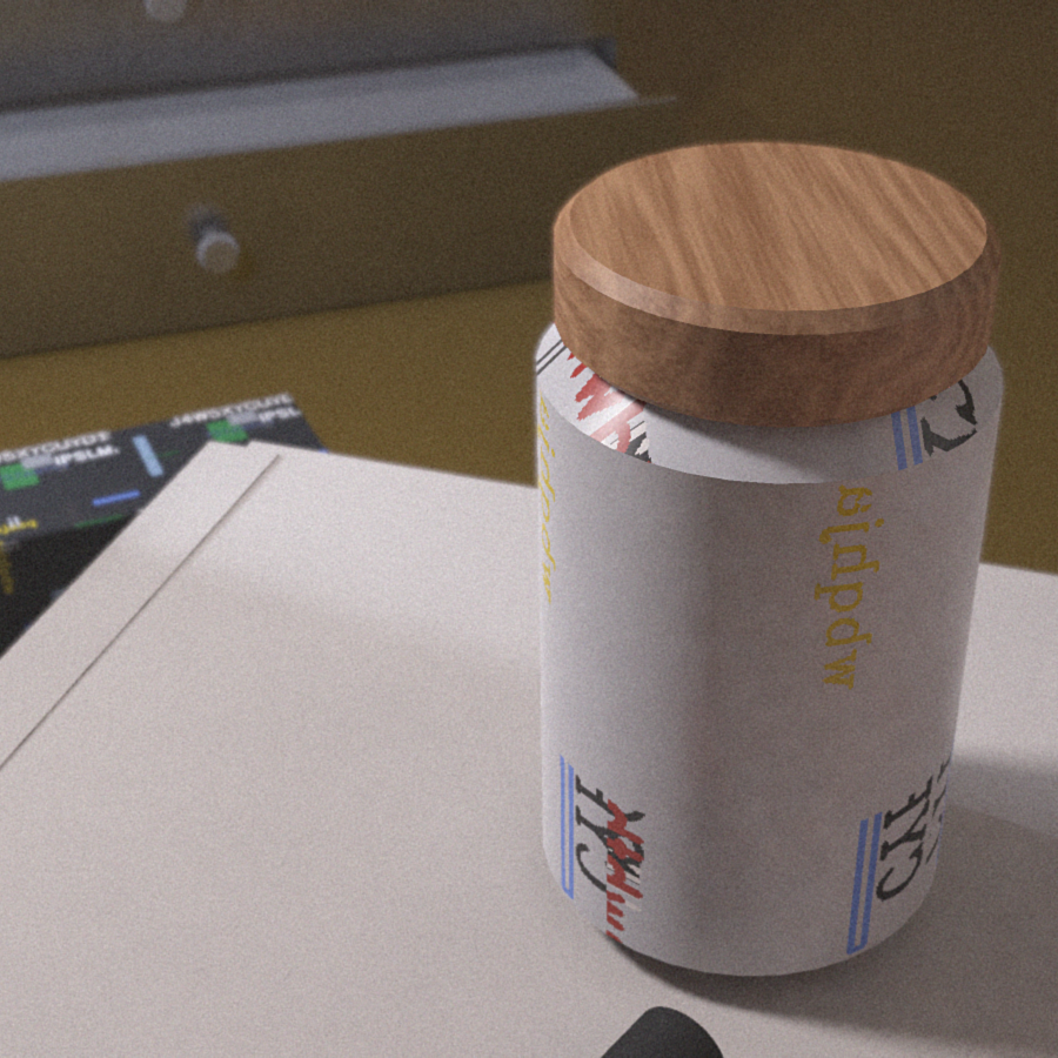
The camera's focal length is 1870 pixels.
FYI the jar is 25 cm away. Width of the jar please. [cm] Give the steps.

Distance from the camera = 25.0 cm (as stated)
Edges: (538, 558), (979, 558)
Size in pixels = 979 - 538 = 441 px
Actual size = distance from the camera × size in pixels / focal length = 25.0 × 441 / 1870 = 5.9 cm
